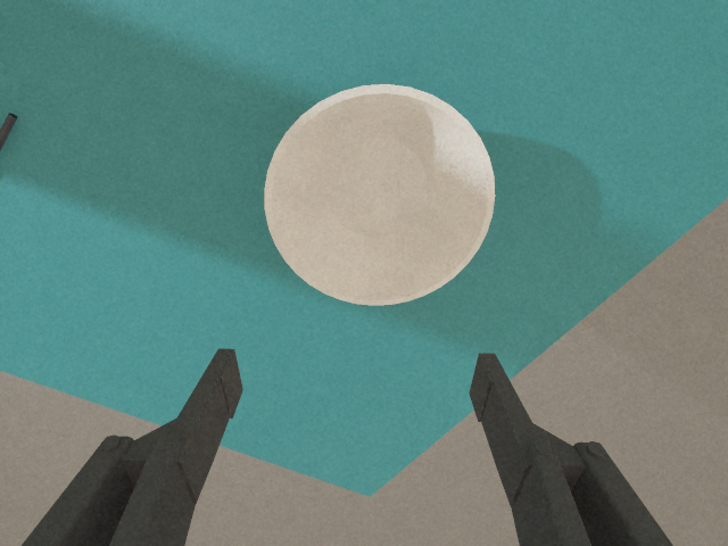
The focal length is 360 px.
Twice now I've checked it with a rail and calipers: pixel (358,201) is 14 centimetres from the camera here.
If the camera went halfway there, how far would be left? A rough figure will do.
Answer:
That comes to 7 centimetres.
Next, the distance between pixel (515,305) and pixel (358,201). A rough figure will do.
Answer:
It comes to 9 centimetres.
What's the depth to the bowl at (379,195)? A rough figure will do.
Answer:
14 centimetres from the camera.
